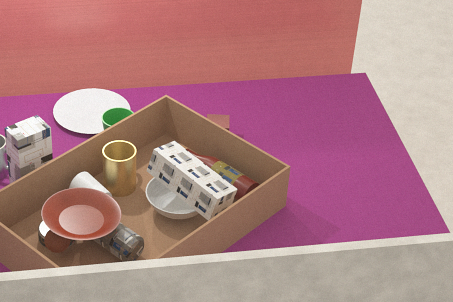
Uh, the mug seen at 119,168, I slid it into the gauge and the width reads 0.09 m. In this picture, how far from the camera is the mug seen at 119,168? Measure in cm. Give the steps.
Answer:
Real size = 9.0 cm (from the question)
Edge pixels: (103, 168), (136, 168)
Size in the image = 136 - 103 = 33 px
Focal length ~ 1030 px
Depth = focal length * real size / size in the image = 1030 * 9.0 / 33 = 280.9 cm
